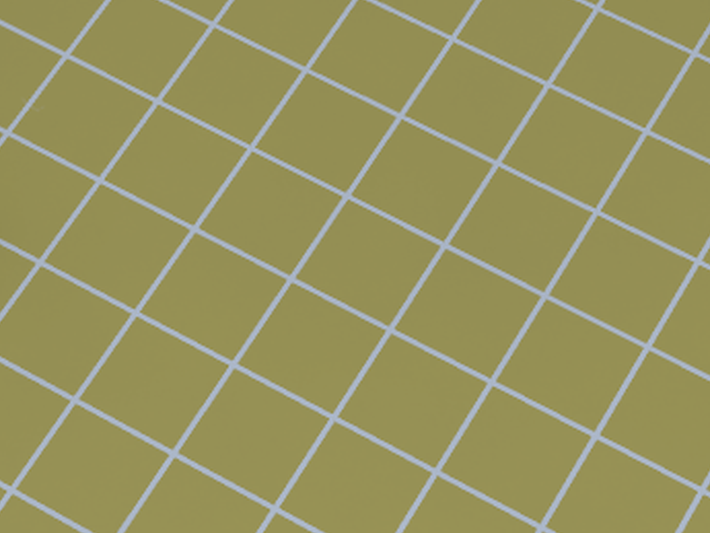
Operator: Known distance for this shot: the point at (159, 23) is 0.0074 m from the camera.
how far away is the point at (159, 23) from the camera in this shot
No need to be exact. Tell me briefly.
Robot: 0.0074 m can't be right. It looks like about 0.43 m.
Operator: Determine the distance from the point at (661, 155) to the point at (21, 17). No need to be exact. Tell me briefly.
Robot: Just about 0.11 m.
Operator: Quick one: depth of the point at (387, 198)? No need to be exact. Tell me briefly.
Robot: The camera is 0.41 m from the point at (387, 198).
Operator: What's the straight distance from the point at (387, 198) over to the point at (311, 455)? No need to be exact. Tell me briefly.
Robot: Roughly 0.05 m in a straight line.
